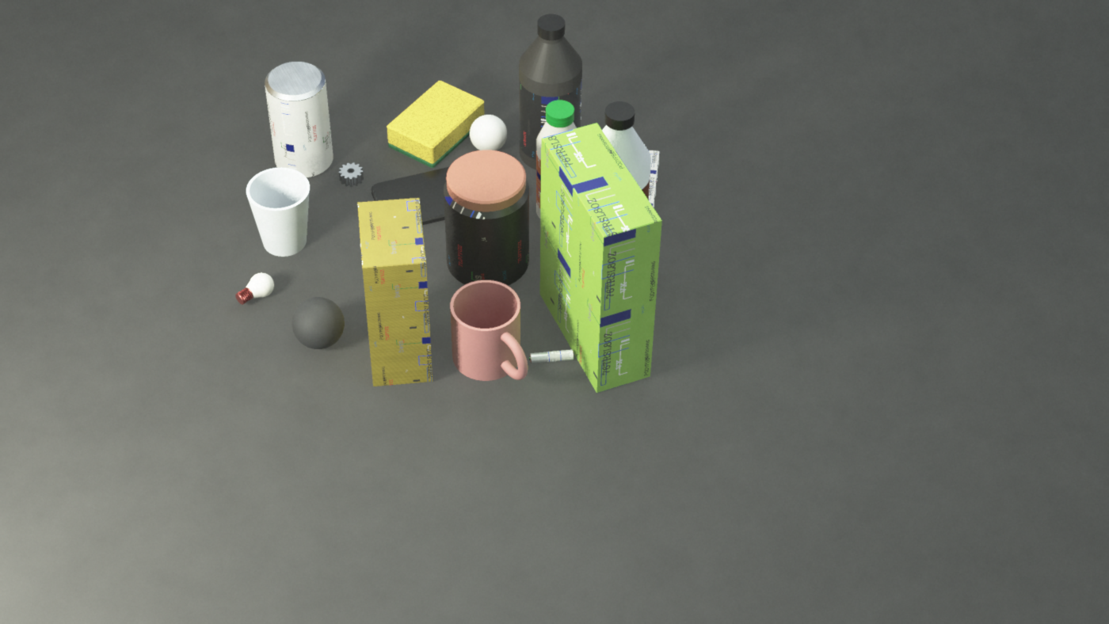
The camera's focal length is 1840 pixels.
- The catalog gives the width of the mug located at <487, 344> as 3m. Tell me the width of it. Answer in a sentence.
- It looks closer to 0.07m, so I'd double-check that 3m.
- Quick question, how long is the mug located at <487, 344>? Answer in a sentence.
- That's around 0.1m.
